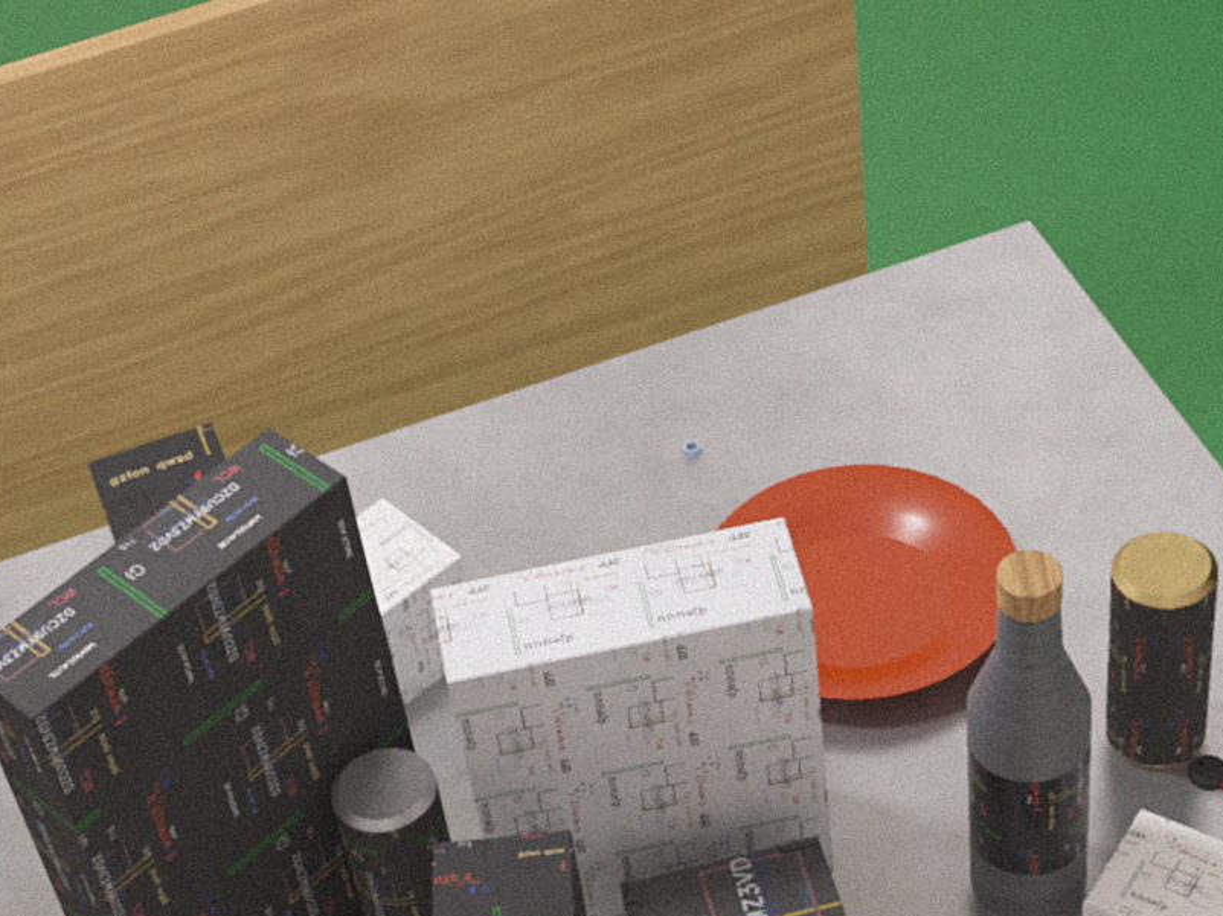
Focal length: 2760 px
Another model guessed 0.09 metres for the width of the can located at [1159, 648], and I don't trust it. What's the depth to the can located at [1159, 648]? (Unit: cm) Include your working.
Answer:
Physical size ≈ 5.1 cm
Edge pixels: (1109, 647), (1211, 651)
Size in pixels = sqrt((1211 - 1109)^2 + (651 - 647)^2) = 102 px
Depth = focal length * physical size / size in pixels = 2760 * 5.1 / 102 = 138.0 cm
